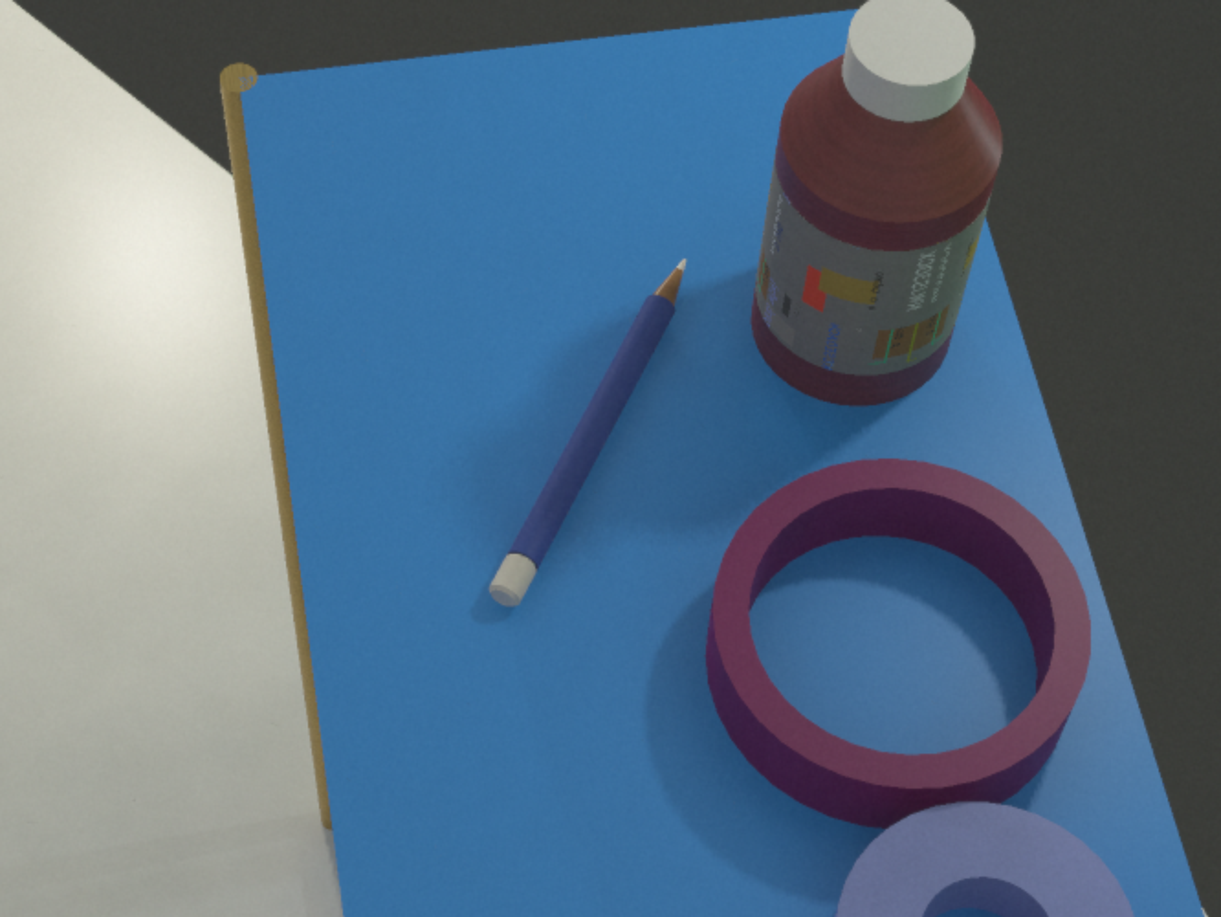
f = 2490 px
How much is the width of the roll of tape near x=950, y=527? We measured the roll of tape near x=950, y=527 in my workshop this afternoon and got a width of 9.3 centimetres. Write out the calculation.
True size: about 9.3 cm, as given
No estimate is needed, so the answer is 9.3 cm.
